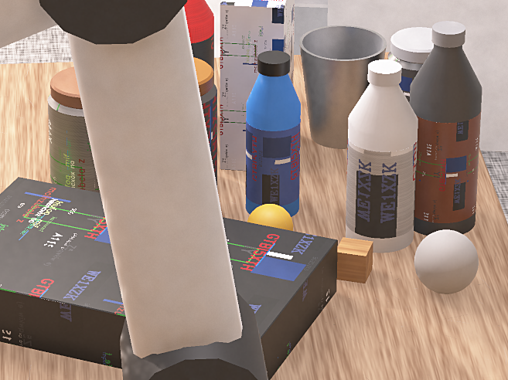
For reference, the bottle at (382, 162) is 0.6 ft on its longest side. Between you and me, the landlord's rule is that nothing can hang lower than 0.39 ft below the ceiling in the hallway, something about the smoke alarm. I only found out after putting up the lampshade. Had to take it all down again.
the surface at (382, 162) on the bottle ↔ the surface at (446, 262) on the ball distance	0.4 ft.
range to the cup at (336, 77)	8.1 ft.
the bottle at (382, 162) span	0.6 ft.
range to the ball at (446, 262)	7.2 ft.
